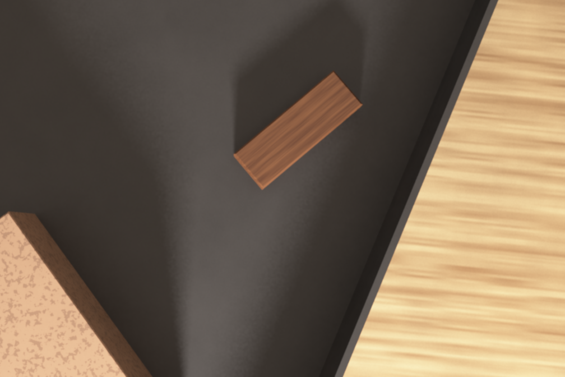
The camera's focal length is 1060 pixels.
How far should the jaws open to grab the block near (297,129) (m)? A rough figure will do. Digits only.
0.03

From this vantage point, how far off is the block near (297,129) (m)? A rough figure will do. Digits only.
0.69

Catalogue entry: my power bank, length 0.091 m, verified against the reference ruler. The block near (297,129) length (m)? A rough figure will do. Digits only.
0.09

